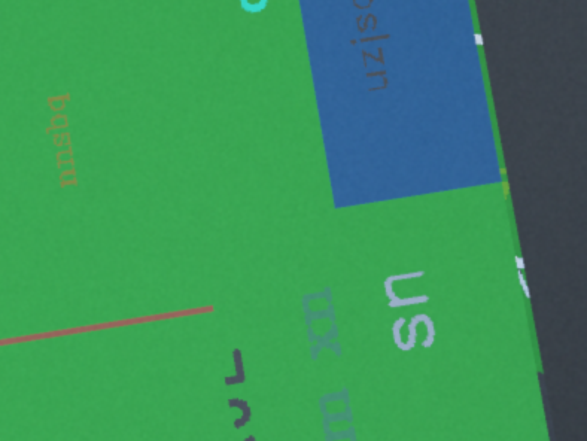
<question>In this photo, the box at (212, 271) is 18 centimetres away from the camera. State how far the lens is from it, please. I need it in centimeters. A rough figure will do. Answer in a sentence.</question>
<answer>Measured from the camera, the box at (212, 271) is 18 centimetres away.</answer>
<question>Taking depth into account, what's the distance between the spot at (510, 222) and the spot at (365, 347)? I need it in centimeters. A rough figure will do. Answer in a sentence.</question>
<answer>A string stretched from the spot at (510, 222) to the spot at (365, 347) would measure 2 centimetres.</answer>
